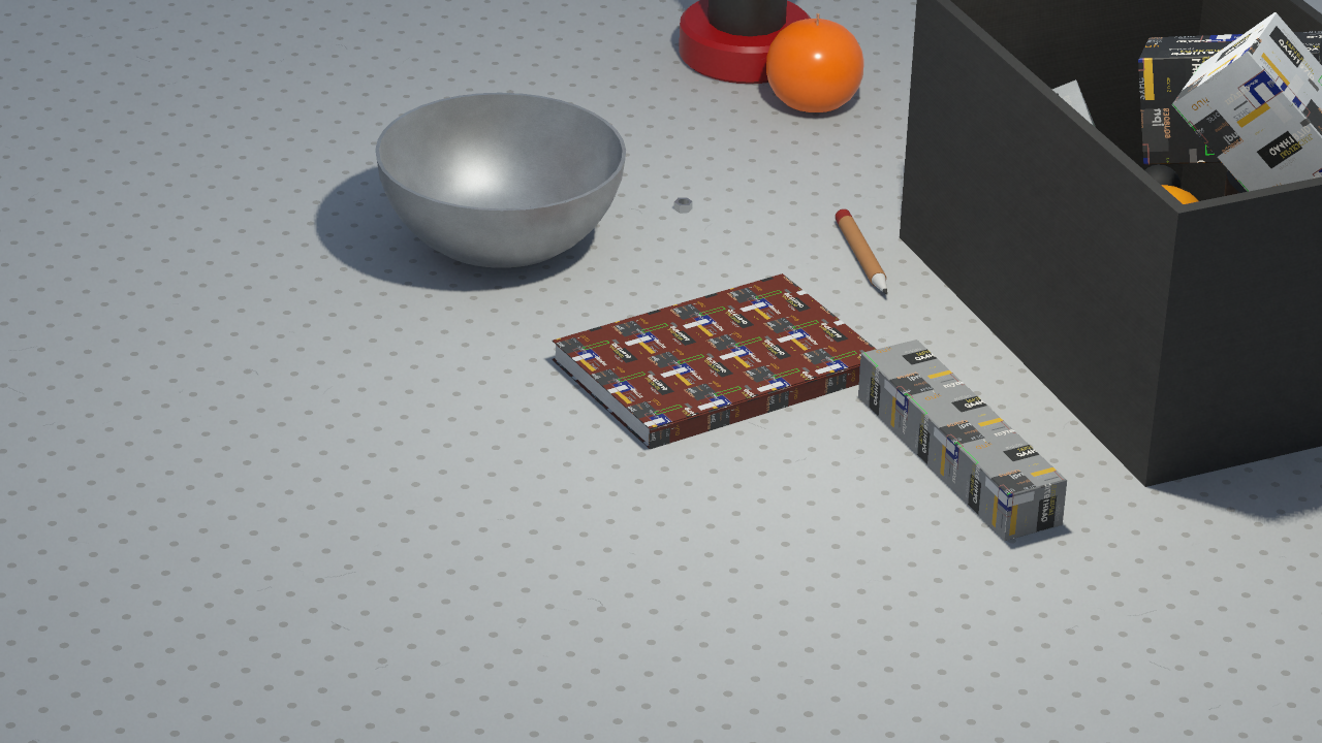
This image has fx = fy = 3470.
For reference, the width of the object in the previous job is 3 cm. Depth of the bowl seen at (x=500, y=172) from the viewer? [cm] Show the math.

True size ≈ 18.2 cm
Endpoints: (380, 180), (621, 180)
Apparent size = 621 - 380 = 241 px
Distance = focal length · true size / apparent size = 3470 · 18.2 / 241 = 262.0 cm
